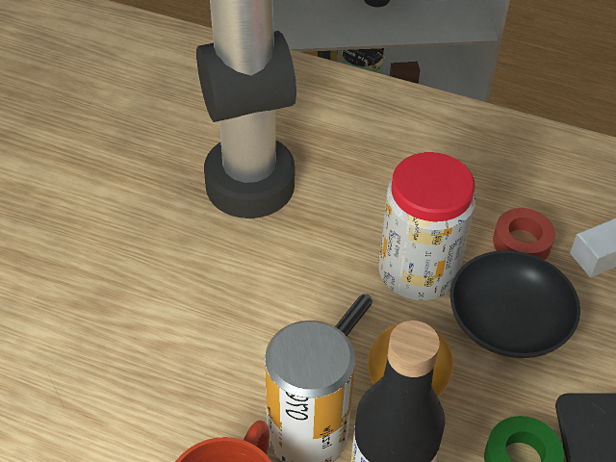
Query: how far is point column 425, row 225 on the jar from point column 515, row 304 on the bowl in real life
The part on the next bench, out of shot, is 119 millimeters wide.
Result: The distance is about 139 millimeters.
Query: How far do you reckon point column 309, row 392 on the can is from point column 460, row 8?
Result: Estimated: 1256 millimeters.
